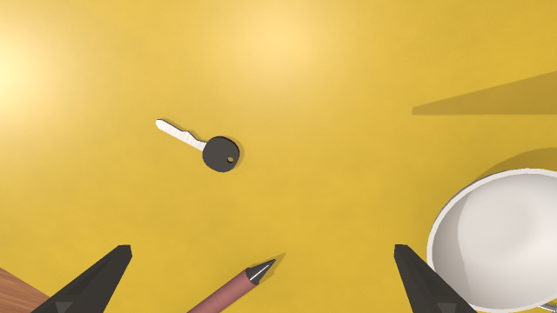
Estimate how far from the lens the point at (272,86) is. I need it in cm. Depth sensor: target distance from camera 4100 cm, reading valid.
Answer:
Roughly 22.3 cm. The 4100 cm figure must have the wrong number or unit.
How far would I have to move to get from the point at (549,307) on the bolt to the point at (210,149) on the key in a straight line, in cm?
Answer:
25 cm
